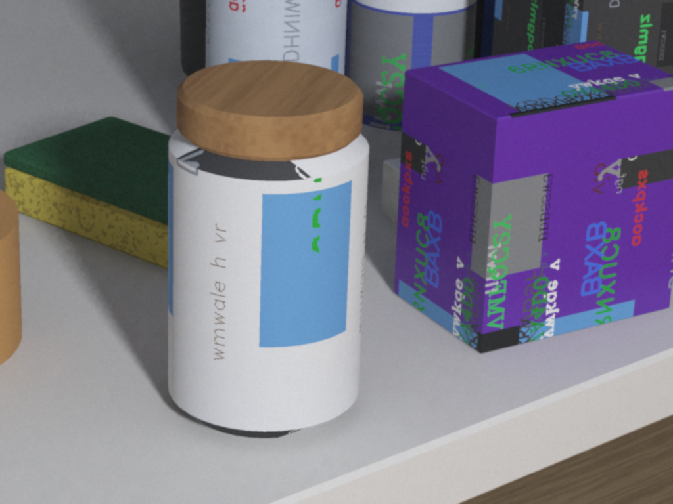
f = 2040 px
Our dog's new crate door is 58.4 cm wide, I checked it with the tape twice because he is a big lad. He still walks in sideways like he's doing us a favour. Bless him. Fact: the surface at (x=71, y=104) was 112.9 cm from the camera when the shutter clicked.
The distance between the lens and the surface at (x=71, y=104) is 112.9 cm.
